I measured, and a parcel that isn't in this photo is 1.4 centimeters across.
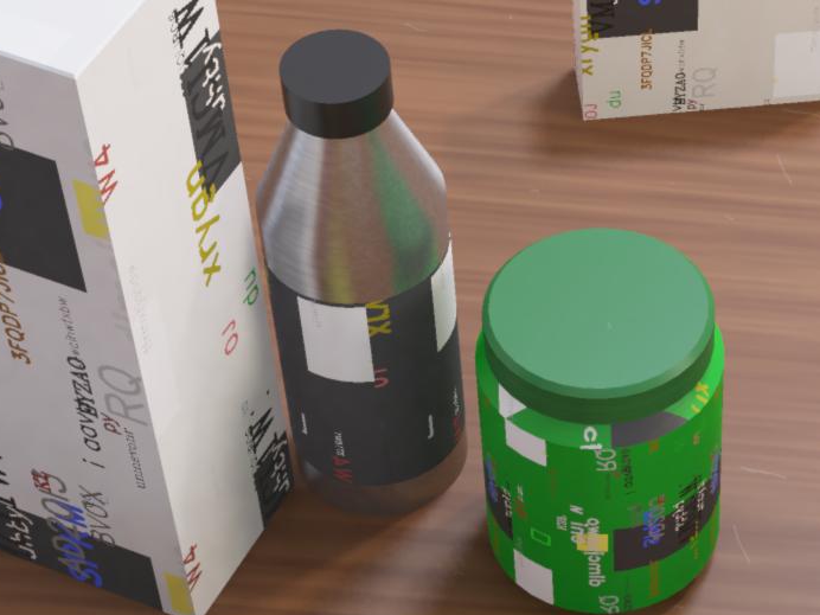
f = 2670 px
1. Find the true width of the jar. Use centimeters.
Approx. 6.9 cm.
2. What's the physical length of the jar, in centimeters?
Approx. 11.6 cm.
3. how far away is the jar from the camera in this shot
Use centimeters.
Approx. 73.6 cm.
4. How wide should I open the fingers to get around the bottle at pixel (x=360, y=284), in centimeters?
Approx. 5.3 cm.
